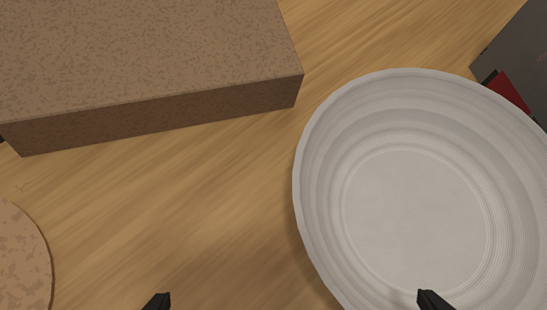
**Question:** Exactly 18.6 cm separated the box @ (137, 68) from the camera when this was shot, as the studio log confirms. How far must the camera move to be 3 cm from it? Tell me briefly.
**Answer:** Going by the figure you gave, it's 15.6 cm.

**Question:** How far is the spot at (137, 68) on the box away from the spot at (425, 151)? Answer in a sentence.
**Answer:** The 3D distance between the spot at (137, 68) on the box and the spot at (425, 151) comes to 14.9 cm.

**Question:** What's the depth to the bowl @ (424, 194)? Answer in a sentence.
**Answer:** Relative to the camera, the bowl @ (424, 194) sits at a depth of 21 cm.

